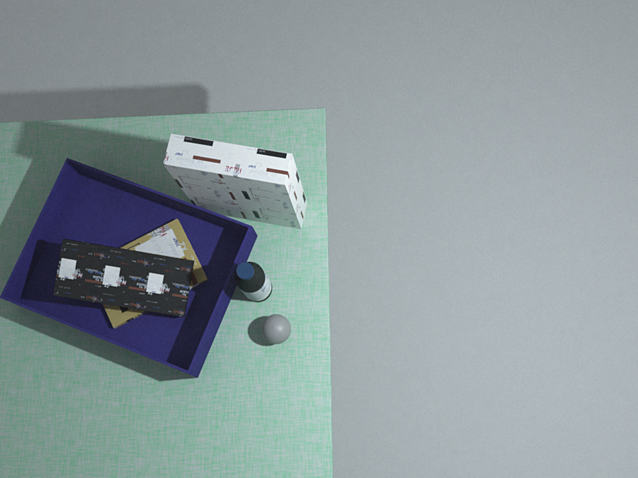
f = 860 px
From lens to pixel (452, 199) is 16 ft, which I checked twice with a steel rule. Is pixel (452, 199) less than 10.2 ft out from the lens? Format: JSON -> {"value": false}
